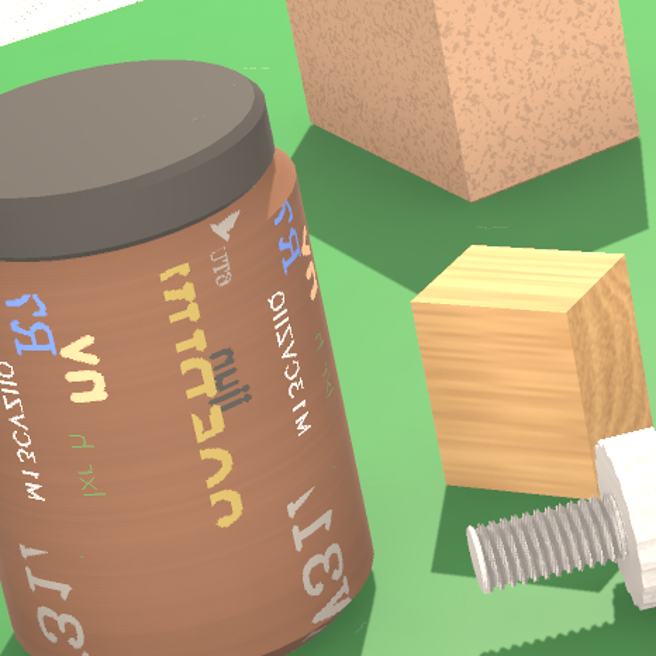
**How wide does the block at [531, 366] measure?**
51mm

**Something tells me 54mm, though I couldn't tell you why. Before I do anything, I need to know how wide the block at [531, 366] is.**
51mm

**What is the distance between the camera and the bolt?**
757mm

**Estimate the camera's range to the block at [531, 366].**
809mm

